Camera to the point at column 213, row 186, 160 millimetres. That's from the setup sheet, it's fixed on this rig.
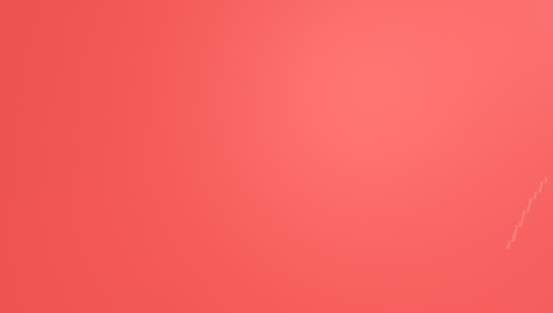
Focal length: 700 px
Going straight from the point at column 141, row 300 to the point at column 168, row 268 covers 9 millimetres.
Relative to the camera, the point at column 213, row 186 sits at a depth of 160 millimetres.
